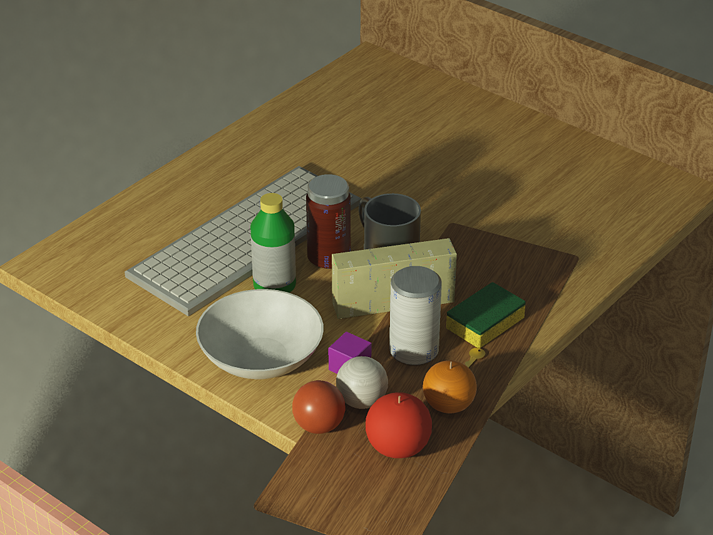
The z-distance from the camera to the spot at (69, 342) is 3.23 m.
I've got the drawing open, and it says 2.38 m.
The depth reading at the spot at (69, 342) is 2.38 m.
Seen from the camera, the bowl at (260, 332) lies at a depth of 1.57 m.
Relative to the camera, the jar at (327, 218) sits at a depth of 1.62 m.
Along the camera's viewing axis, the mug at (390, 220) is 1.67 m out.
